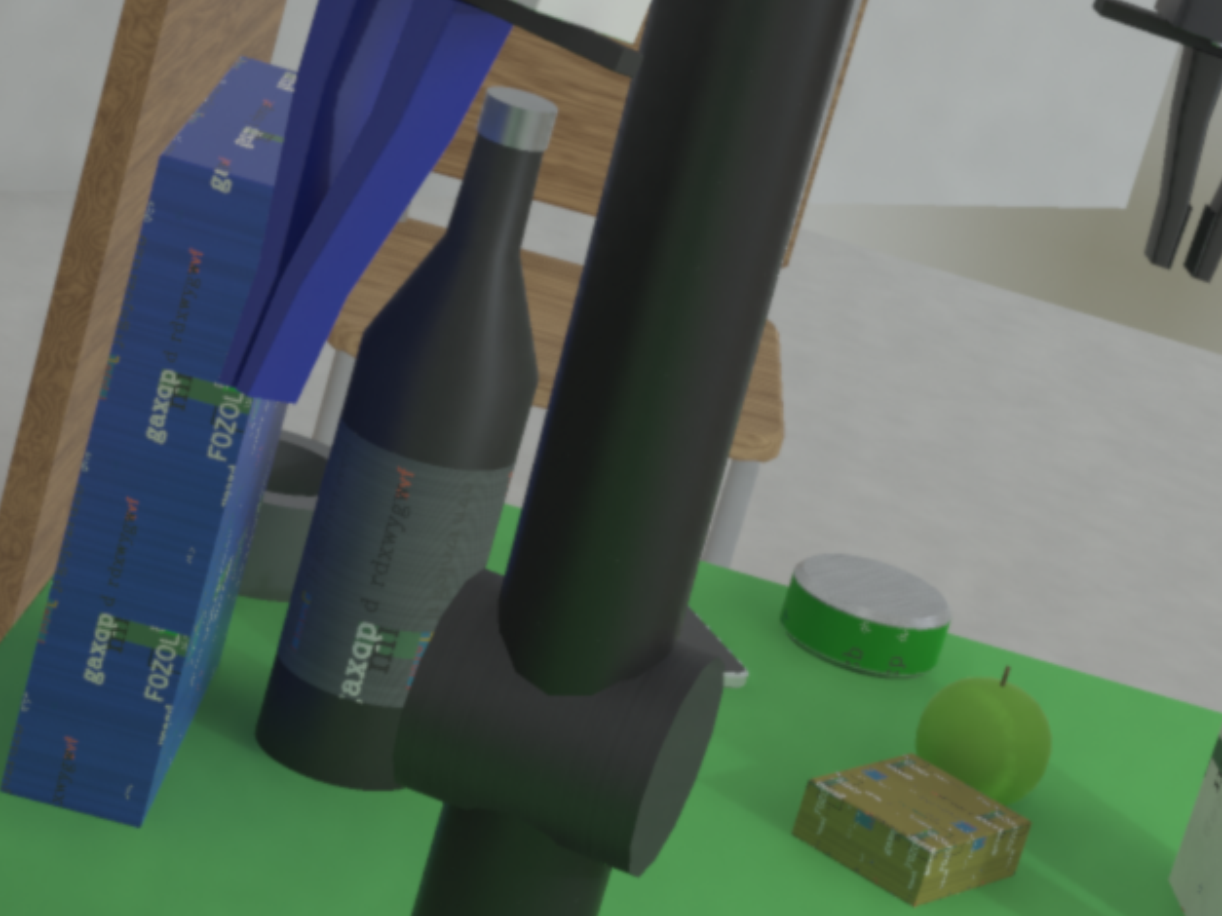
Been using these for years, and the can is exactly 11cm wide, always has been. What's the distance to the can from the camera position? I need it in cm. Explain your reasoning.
True size = 11.0 cm (your figure)
Edge pixels: (788, 592), (943, 641)
Size in the image = √((943 − 788)² + (641 − 592)²) = 163 px
Focal length ≈ 3760 px
Depth = focal length × true size / size in the image = 3760 × 11.0 / 163 = 253.7 cm
